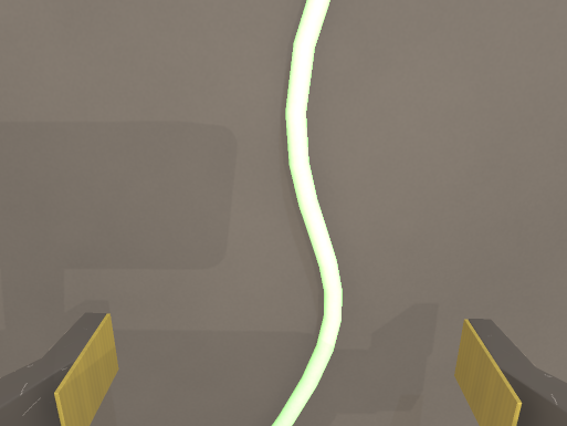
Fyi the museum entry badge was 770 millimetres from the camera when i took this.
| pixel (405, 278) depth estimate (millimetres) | 116 |
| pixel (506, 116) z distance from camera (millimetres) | 102 |
